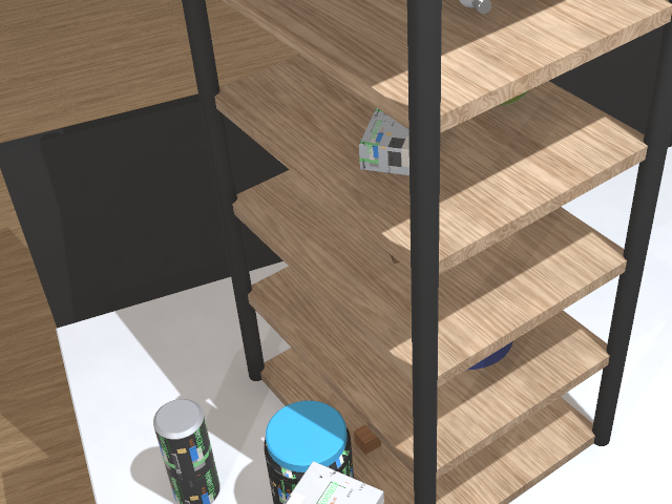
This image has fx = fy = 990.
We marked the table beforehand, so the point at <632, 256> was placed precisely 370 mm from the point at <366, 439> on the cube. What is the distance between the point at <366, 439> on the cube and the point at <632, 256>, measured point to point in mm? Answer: 370 mm
